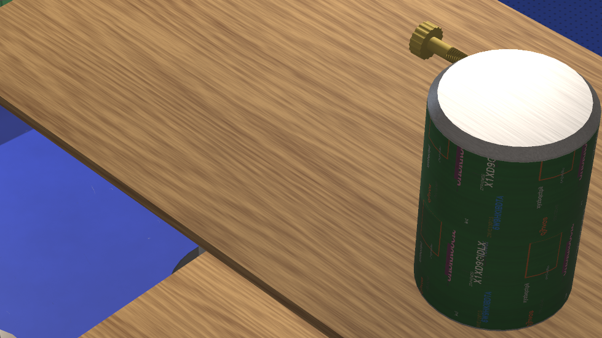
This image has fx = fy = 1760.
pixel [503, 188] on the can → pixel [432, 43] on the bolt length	21.7 cm
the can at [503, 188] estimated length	12.6 cm
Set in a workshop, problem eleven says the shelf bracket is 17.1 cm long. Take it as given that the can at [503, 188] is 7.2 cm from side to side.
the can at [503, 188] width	7.2 cm
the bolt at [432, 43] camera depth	92.9 cm
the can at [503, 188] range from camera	73.2 cm
